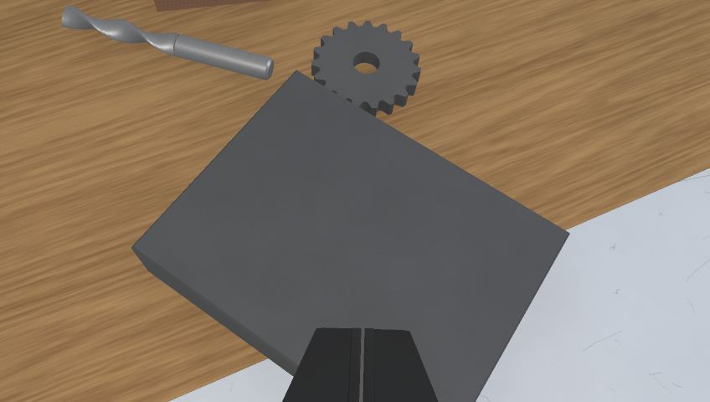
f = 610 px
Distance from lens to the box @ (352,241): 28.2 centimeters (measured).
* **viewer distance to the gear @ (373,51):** 36.2 centimeters
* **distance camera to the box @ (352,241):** 28.2 centimeters
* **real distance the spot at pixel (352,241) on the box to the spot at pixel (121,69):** 18.4 centimeters
